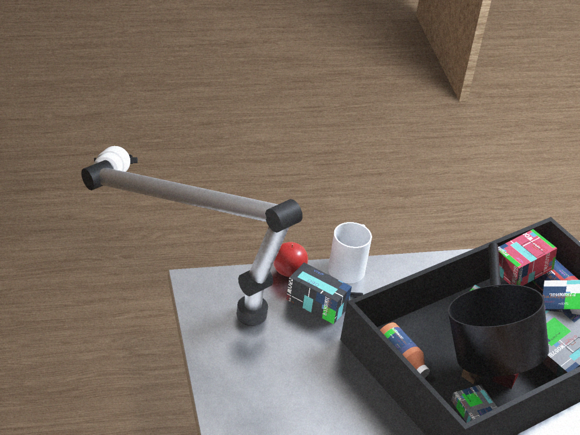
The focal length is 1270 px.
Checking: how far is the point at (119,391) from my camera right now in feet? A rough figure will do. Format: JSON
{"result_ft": 11}
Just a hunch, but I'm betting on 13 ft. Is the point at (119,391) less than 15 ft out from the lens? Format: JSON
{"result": true}
